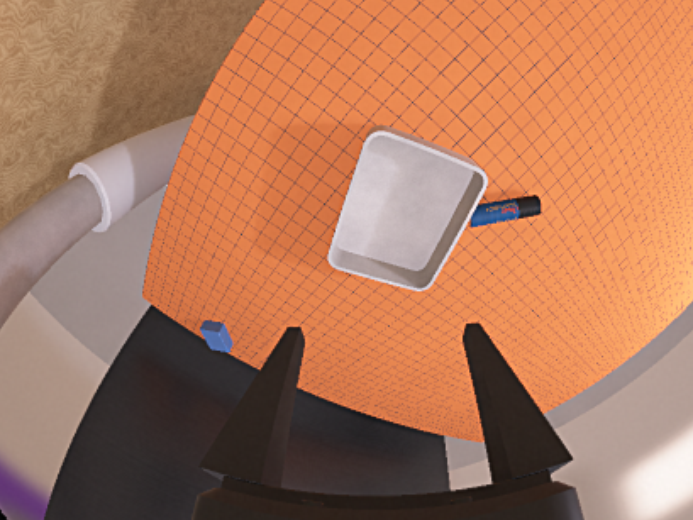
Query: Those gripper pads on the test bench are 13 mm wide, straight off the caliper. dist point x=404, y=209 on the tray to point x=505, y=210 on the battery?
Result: About 85 mm.
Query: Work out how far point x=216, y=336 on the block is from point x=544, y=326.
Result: About 423 mm.
